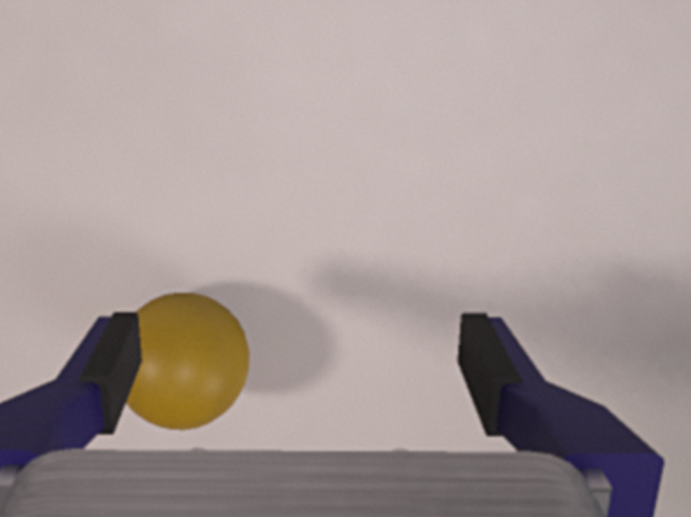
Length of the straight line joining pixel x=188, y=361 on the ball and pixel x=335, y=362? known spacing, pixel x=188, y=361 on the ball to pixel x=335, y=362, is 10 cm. 10 cm
